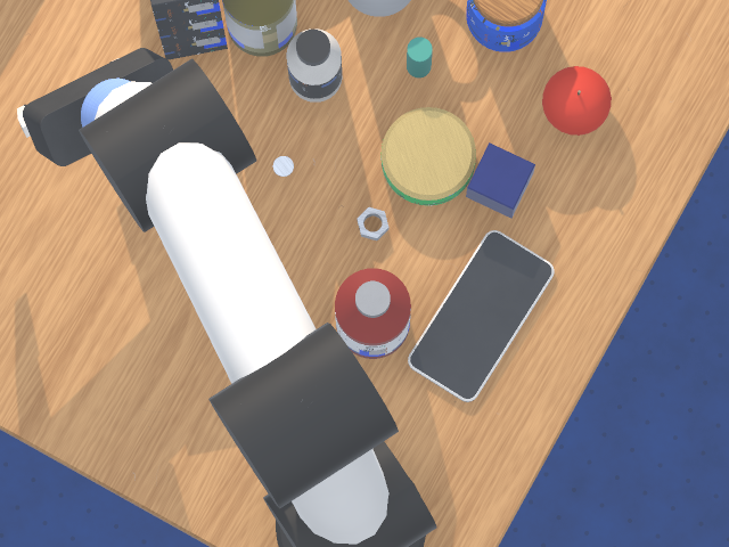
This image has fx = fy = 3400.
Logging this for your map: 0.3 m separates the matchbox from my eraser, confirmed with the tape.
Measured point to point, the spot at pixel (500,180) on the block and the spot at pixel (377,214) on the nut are 0.1 m apart.
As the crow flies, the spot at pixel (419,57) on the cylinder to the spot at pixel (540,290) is 0.2 m.
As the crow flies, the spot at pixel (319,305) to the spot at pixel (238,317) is 0.4 m.
